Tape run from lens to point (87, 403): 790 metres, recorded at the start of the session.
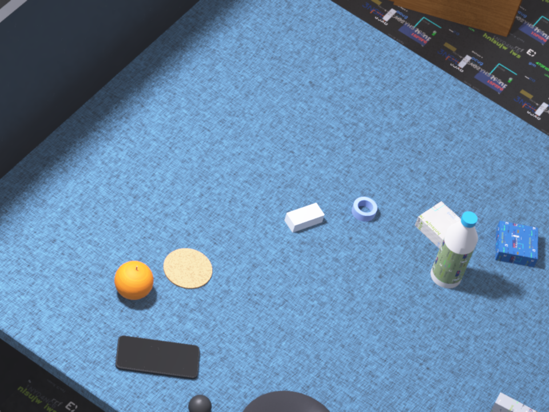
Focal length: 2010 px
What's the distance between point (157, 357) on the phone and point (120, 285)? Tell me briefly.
Close to 0.15 metres.
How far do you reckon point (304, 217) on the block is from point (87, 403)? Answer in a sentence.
They're about 1.03 metres apart.
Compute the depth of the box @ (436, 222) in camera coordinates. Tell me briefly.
Close to 4.01 metres.
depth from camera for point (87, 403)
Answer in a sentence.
I think there's been a mix-up: it looks like 4.75 metres, not 790 metres.
